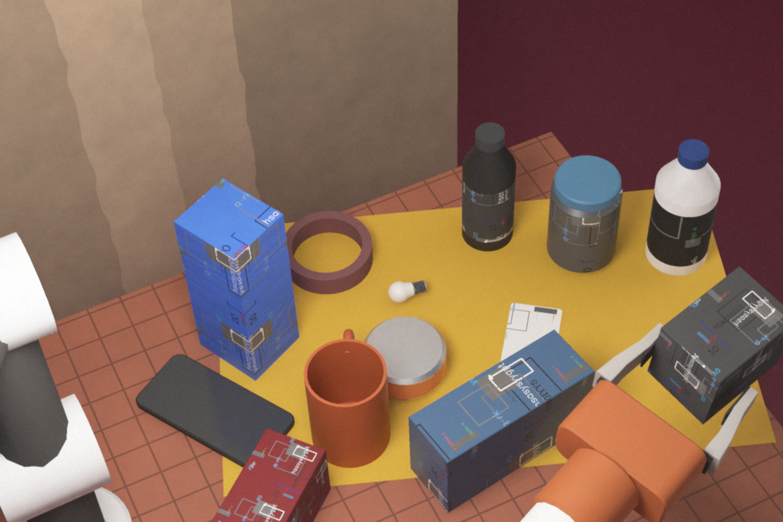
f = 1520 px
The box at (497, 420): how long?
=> 0.2 meters
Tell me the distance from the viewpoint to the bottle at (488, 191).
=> 1.57 meters
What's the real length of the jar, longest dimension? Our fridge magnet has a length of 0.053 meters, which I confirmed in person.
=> 0.13 meters
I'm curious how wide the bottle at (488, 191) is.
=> 0.05 meters
